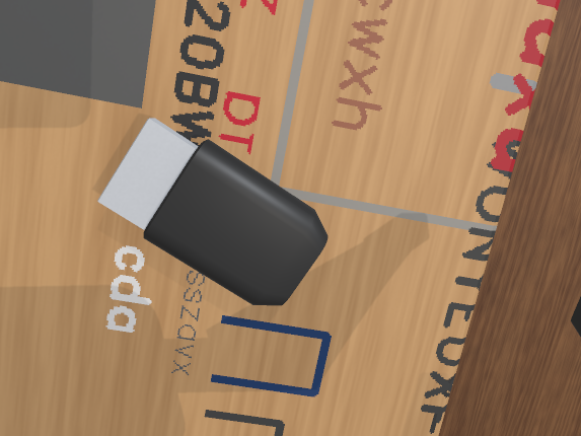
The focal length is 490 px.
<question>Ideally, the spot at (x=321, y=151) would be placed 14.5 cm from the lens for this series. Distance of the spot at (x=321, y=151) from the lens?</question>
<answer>About 12.4 cm.</answer>
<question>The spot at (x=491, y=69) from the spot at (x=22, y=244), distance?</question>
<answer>My estimate is 12.6 cm.</answer>
